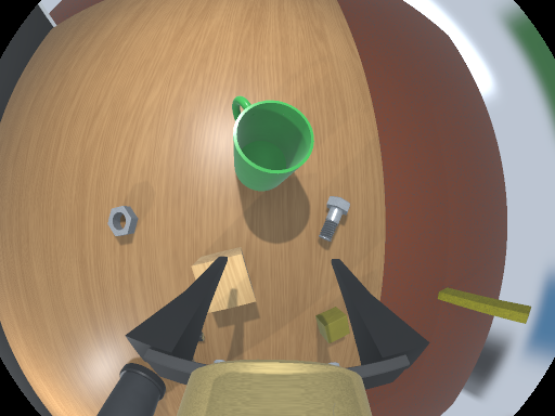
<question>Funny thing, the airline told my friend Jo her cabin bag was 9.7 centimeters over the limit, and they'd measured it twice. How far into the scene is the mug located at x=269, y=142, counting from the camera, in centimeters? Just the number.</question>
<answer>26.9</answer>
